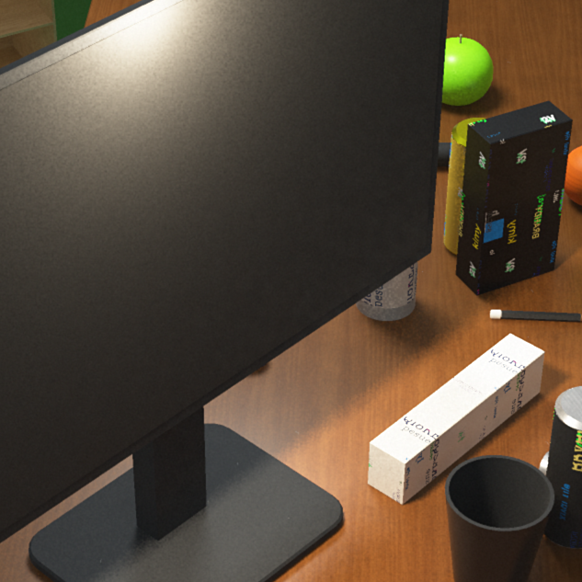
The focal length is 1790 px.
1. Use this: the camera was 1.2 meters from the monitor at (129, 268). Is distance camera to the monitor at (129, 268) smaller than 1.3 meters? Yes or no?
Yes
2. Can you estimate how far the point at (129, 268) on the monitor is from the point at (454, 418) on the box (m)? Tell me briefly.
It comes to 0.4 meters.
